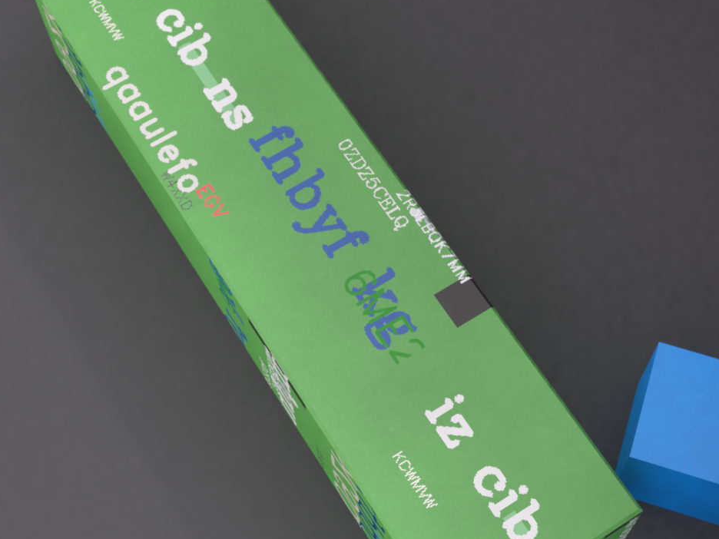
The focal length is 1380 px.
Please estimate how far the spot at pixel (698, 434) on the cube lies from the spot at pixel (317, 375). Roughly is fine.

9 centimeters

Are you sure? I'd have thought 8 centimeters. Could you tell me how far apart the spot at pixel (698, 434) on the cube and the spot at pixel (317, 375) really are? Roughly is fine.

9 centimeters

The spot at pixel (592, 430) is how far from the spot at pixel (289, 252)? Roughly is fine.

9 centimeters

